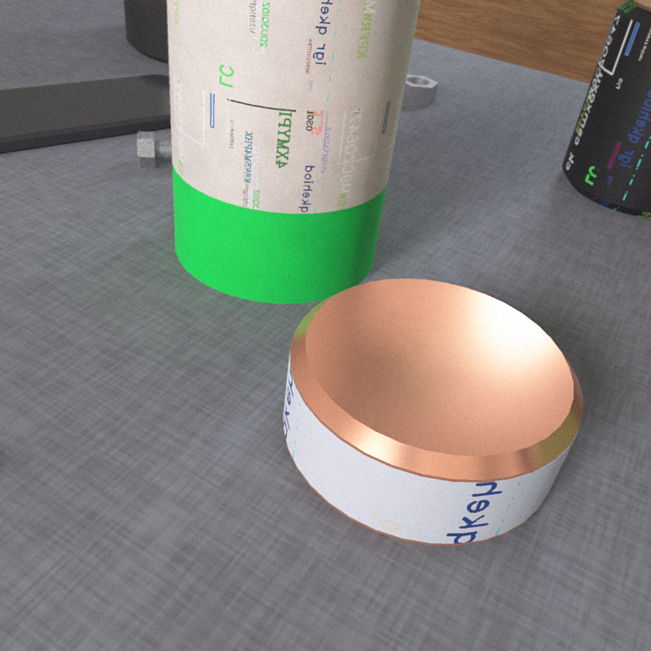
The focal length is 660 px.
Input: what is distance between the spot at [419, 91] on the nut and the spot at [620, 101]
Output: 15.7 cm
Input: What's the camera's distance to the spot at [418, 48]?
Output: 58.9 cm
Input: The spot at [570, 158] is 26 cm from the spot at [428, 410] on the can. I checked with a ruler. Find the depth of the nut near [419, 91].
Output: 45.7 cm
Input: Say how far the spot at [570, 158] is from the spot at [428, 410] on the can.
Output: 26 cm
